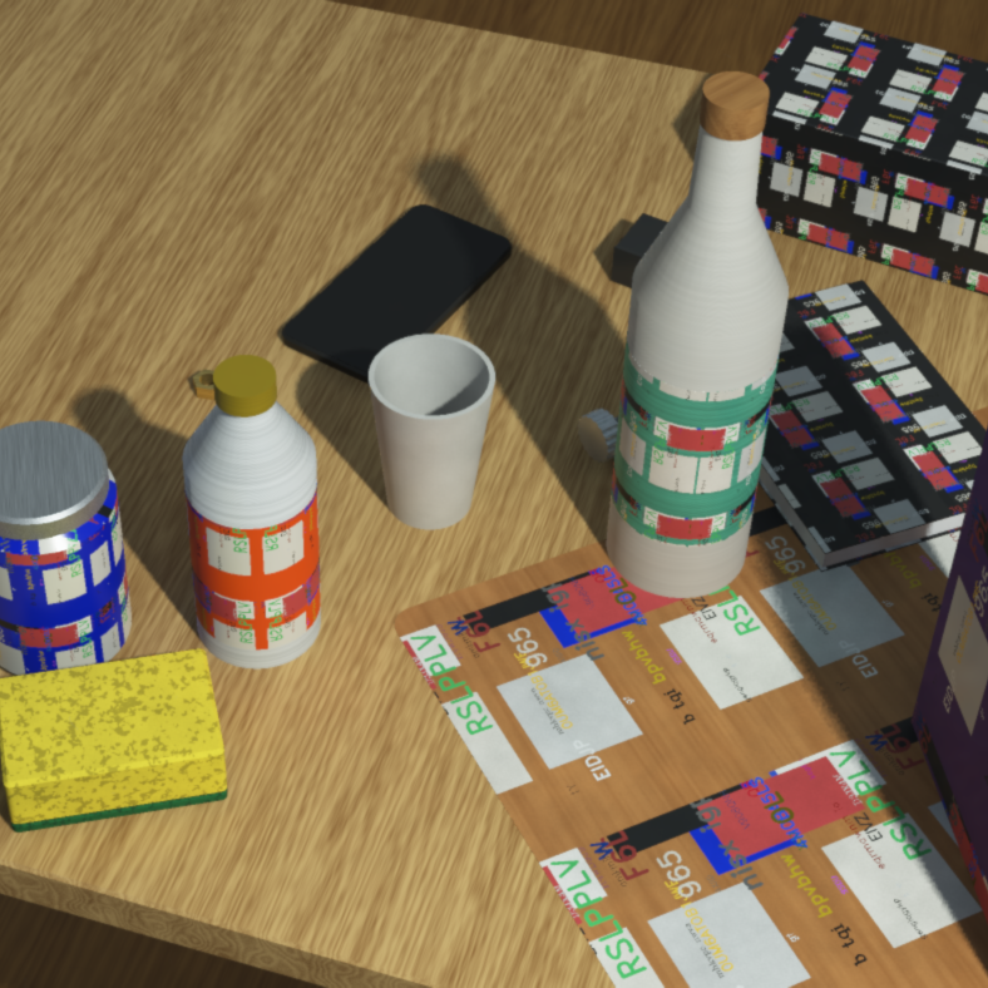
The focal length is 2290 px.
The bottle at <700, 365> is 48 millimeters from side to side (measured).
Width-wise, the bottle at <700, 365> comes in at 48 millimeters.
